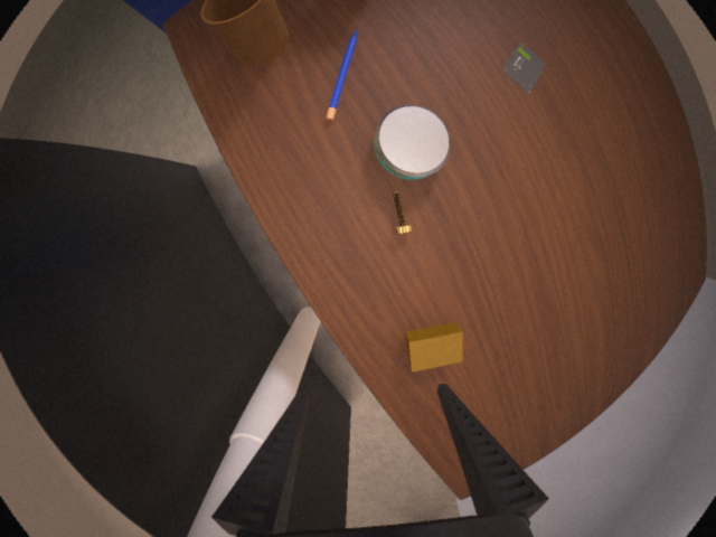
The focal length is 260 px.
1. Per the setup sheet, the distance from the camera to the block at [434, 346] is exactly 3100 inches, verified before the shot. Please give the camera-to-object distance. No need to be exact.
3100 inches can't be right. It looks like about 12 inches.
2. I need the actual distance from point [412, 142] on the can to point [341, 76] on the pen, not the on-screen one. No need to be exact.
roughly 5 inches
